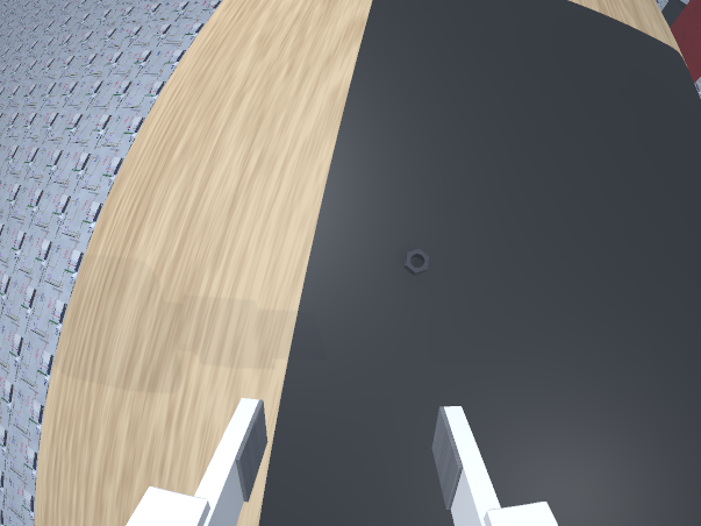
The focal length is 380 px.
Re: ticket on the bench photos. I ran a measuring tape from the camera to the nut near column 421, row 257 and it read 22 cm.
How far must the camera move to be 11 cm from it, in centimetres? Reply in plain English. That would be 11 cm.
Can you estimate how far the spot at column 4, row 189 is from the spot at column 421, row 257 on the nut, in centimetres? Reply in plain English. The direct distance between the spot at column 421, row 257 on the nut and the spot at column 4, row 189 works out to 185.2 cm.
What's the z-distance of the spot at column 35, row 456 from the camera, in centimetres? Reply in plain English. Along the camera's viewing axis, the spot at column 35, row 456 is 85.4 cm out.
